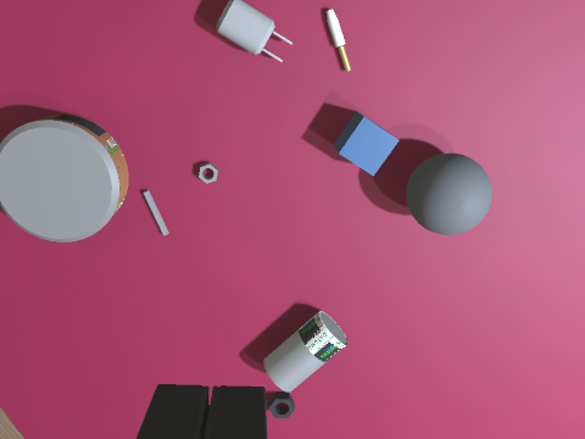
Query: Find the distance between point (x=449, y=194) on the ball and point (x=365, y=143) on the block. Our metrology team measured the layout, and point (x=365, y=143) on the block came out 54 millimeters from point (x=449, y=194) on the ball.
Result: 54 millimeters
